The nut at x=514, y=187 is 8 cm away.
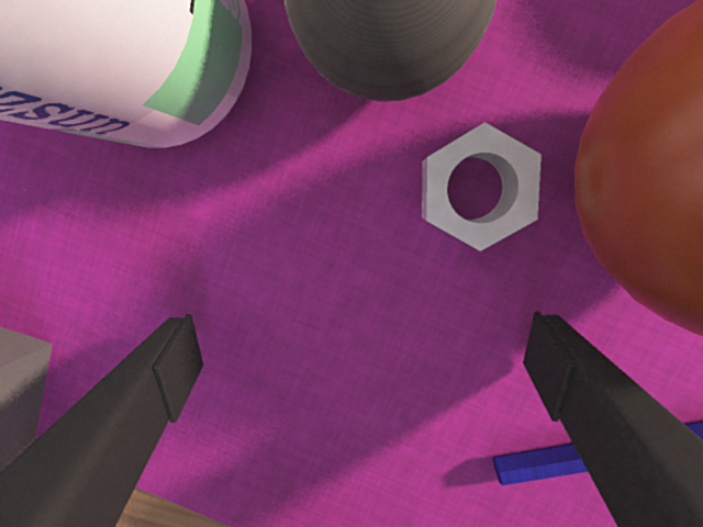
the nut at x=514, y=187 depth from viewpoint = 8 cm
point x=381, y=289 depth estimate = 9.4 cm
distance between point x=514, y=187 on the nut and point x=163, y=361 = 7.2 cm
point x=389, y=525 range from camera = 10.4 cm
